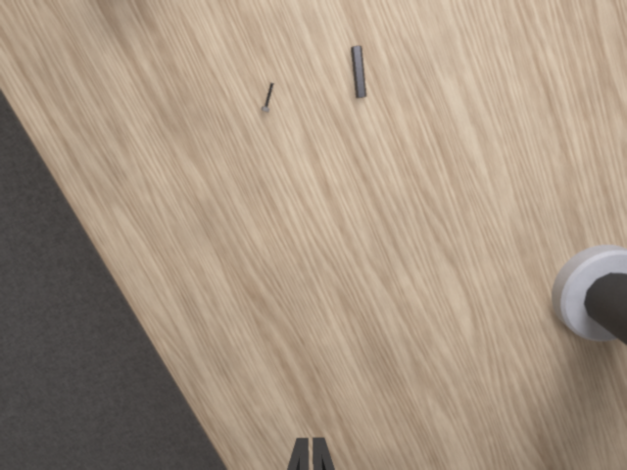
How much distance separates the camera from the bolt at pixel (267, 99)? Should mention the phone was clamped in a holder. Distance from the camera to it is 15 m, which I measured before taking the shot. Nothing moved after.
About 15.3 inches, going by the photo. Is 15 m a typo?
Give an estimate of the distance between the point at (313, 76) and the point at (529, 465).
about 17.9 inches
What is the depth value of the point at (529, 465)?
about 19.6 inches
